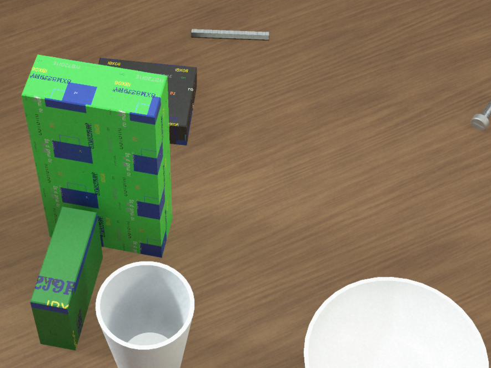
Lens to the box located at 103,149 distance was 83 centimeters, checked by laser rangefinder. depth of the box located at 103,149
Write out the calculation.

Depth = 83.0 cm (your figure)
Answer: 83.0 cm
